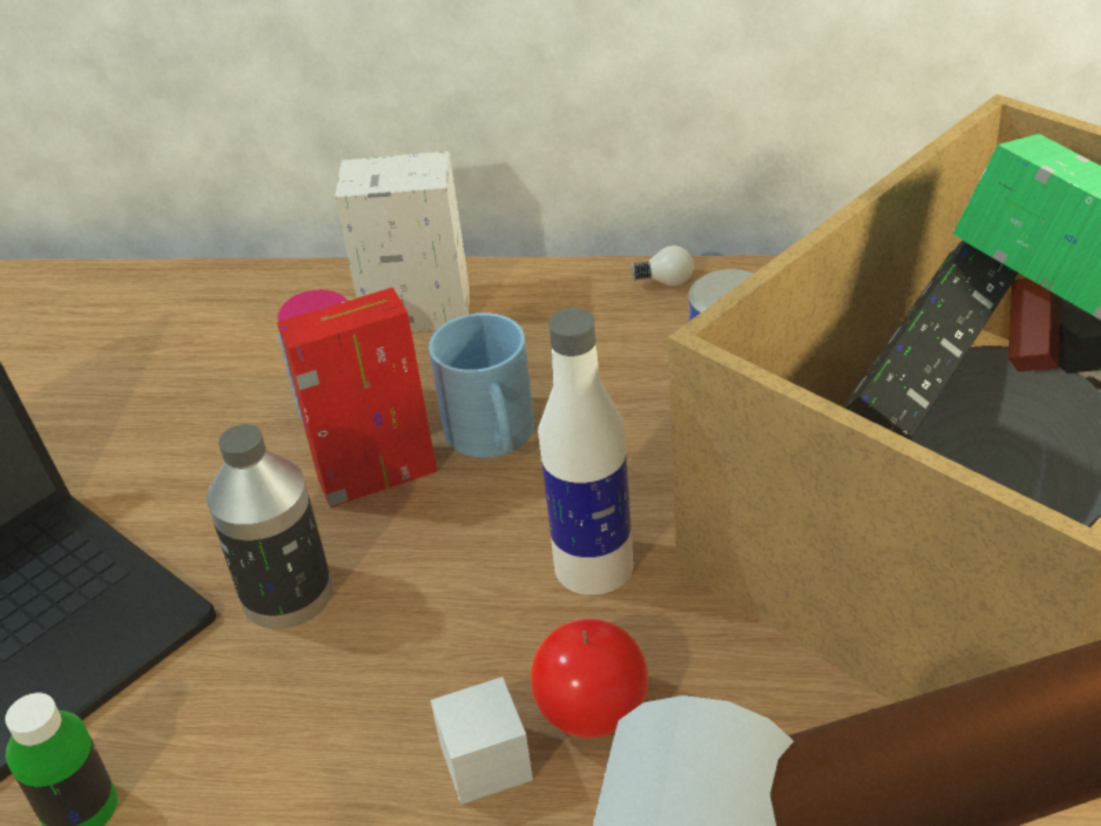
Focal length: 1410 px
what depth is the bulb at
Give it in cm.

131 centimetres.

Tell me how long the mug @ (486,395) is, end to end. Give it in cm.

11.9 centimetres.

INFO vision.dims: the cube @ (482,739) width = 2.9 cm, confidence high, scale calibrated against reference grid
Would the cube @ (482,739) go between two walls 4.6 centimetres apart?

Yes.

